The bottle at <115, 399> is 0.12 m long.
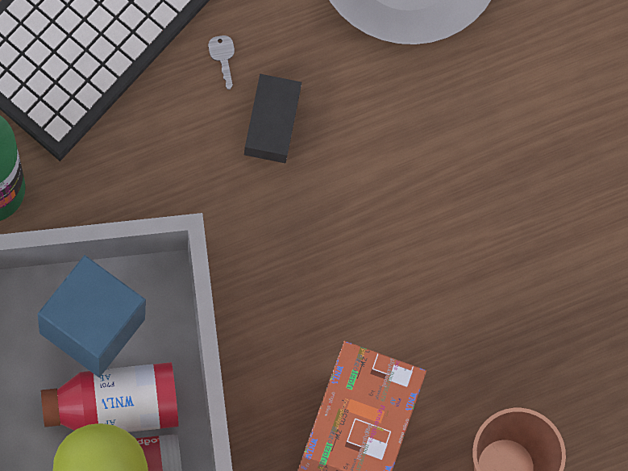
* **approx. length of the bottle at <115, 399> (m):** 0.12
